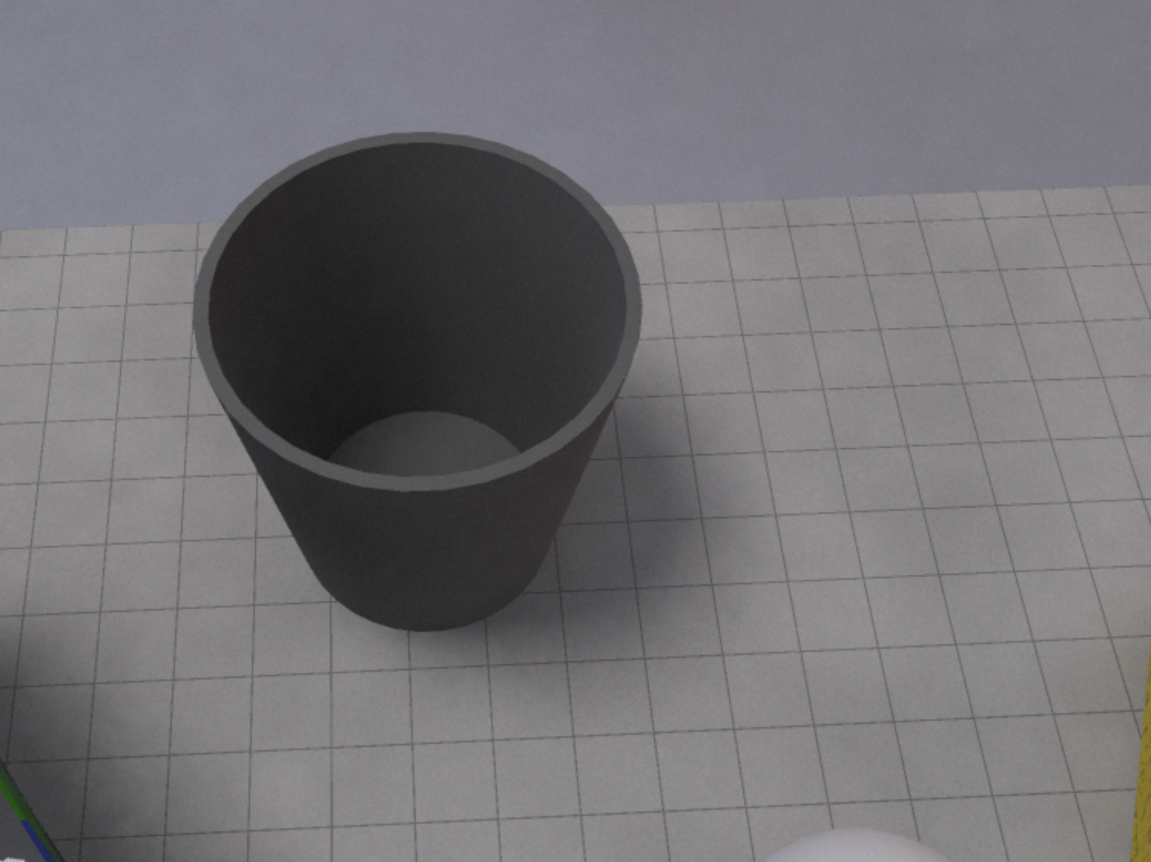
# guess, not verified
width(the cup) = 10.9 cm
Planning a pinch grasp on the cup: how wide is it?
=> 8.3 cm.
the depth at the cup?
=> 37.3 cm.
